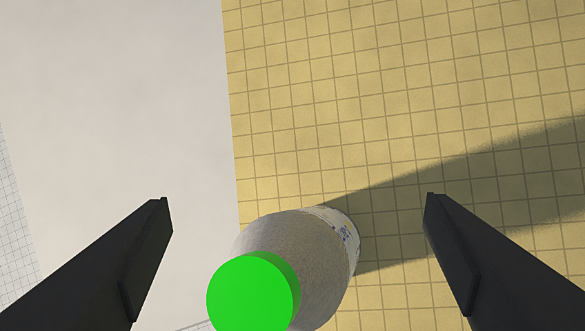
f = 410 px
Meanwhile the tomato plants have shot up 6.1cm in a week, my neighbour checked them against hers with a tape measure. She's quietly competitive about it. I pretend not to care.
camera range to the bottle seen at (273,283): 13.4cm
